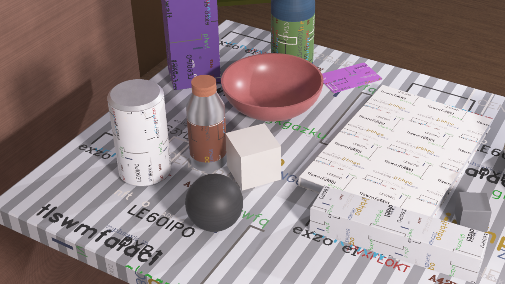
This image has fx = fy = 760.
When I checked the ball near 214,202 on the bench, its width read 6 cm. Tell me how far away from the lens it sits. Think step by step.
Actual size ≈ 6.0 cm (your figure)
Opposite edges: (185, 202), (243, 202)
Size in the image = 243 − 185 = 58 px
Depth = focal length × actual size ÷ size in the image = 760 × 6.0 ÷ 58 = 78.6 cm
